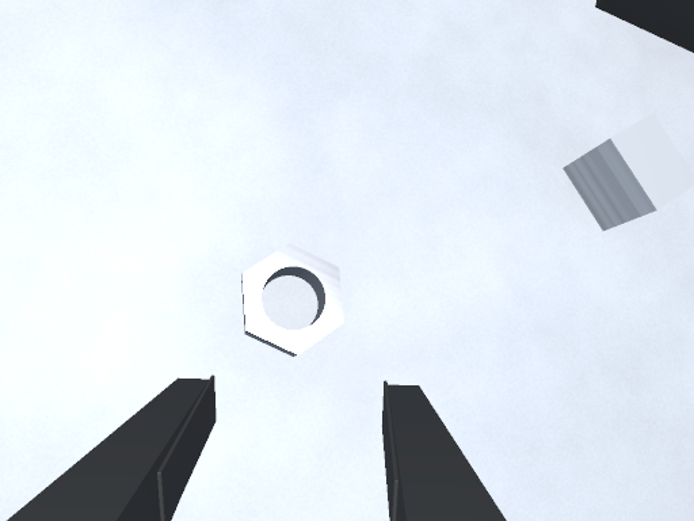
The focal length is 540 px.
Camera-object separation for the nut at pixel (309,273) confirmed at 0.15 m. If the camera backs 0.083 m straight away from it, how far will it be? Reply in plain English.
It works out to 0.233 m.

